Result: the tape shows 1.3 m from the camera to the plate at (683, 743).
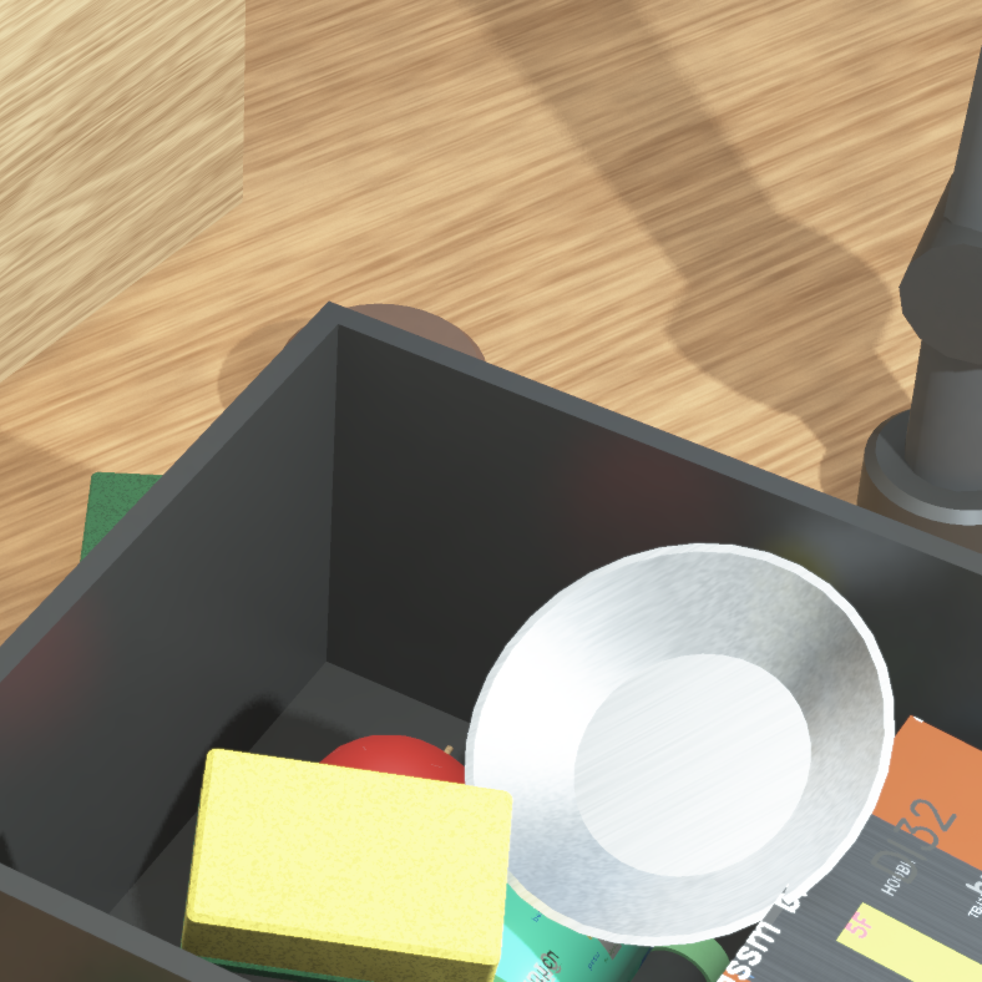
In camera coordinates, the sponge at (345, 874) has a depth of 1.2 m.
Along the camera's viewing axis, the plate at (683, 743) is 1.3 m out.
